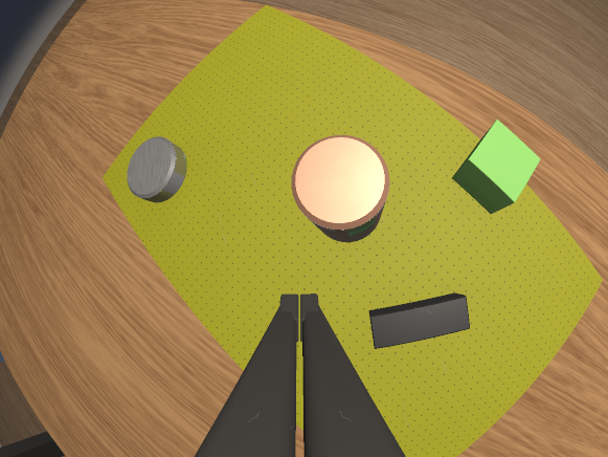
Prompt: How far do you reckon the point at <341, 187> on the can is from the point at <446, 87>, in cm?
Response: 23.5

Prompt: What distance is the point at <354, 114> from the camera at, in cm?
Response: 33.5

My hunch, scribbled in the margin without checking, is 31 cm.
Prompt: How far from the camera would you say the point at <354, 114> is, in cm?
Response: 33.5

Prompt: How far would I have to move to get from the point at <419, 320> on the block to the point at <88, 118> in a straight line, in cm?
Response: 62.2

